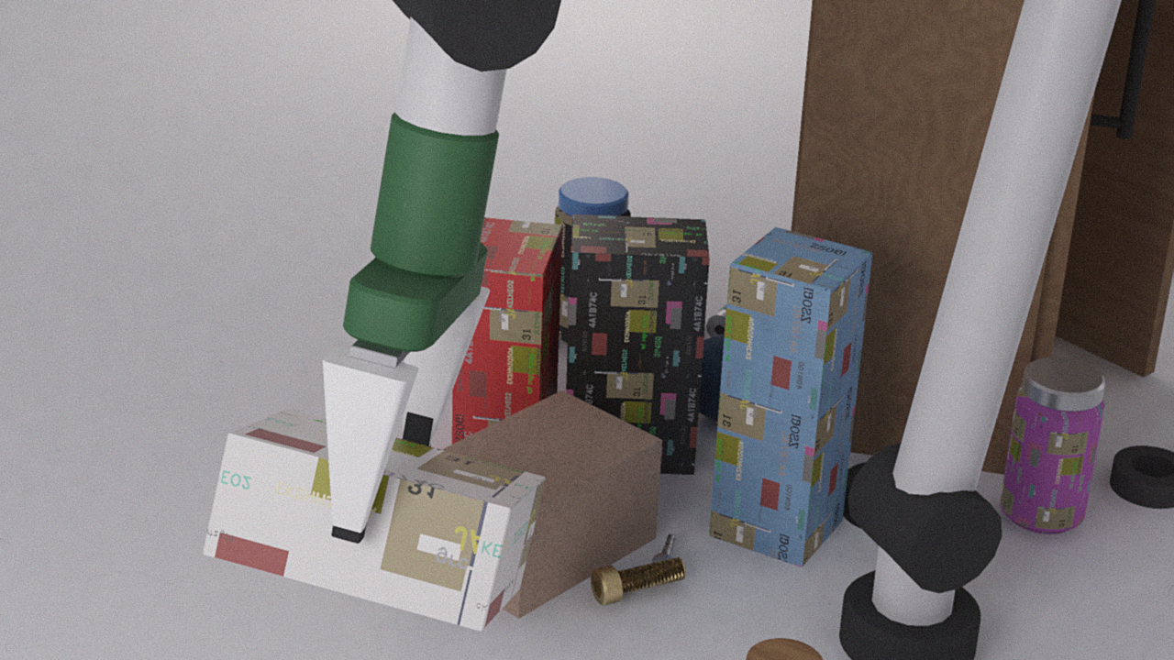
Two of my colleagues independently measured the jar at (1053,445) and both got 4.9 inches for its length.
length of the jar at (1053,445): 4.9 inches.
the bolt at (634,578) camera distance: 52.7 inches.
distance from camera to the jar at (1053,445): 54.9 inches.
